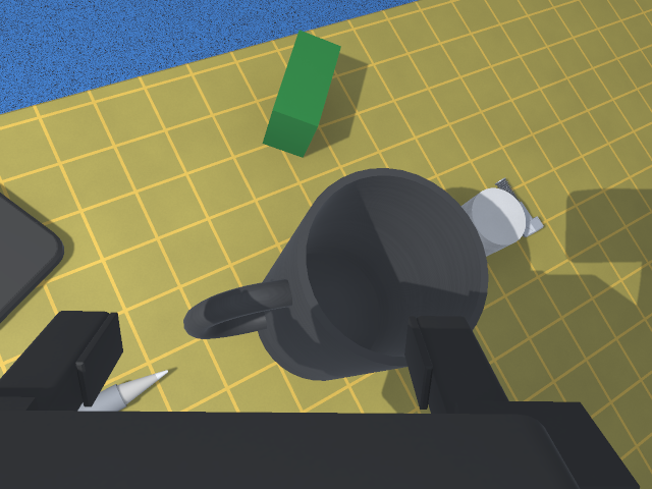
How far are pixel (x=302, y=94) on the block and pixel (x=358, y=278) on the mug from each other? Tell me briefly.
Around 103 mm, point to point.
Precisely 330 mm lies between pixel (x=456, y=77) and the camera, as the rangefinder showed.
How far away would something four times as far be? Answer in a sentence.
Going by the figure you gave, it's 1320 mm.
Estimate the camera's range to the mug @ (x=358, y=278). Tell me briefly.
268 mm from the camera.
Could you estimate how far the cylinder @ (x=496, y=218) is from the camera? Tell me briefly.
Depth: 274 mm.
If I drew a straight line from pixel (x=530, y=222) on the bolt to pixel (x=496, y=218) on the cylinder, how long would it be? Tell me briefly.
Straight line: 36 mm.
